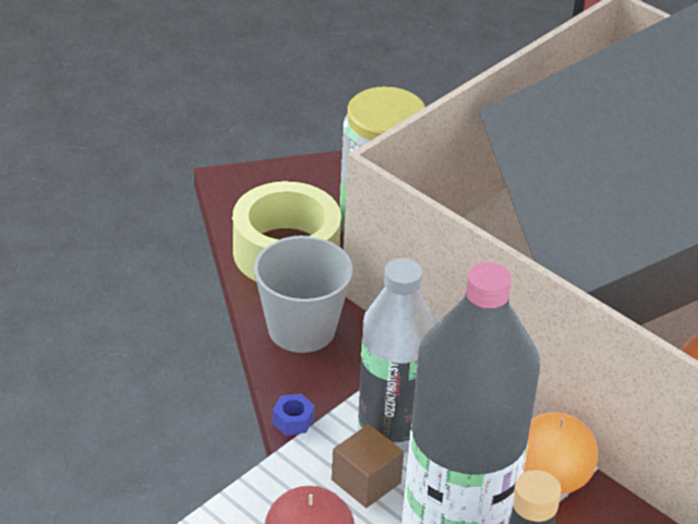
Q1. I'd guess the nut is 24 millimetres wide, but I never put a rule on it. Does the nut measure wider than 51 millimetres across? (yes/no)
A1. No

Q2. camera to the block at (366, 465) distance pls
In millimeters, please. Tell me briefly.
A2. 1328 millimetres or so.

